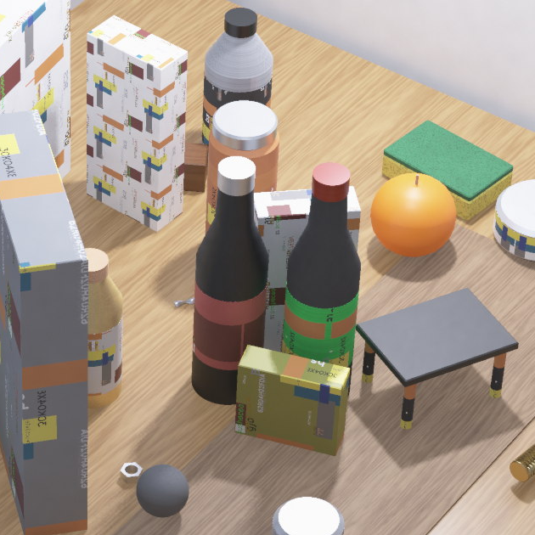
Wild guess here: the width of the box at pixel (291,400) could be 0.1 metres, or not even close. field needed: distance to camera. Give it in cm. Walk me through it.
Actual size ≈ 9.2 cm
Edges: (237, 387), (345, 413)
Apparent size = √((345 − 237)² + (413 − 387)²) = 111 px
Focal length ≈ 2710 px
Depth = focal length × actual size / apparent size = 2710 × 9.2 / 111 = 224.6 cm
